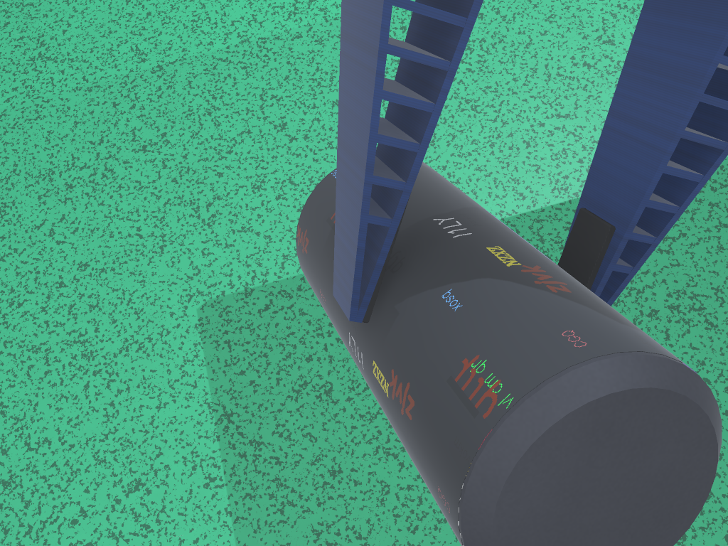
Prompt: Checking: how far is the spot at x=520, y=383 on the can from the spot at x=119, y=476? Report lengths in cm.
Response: About 123.7 centimetres

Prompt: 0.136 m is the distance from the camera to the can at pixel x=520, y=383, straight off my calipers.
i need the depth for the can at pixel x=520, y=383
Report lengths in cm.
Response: 13.6 centimetres

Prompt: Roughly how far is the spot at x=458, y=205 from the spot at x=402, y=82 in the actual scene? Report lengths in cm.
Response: About 3.8 centimetres

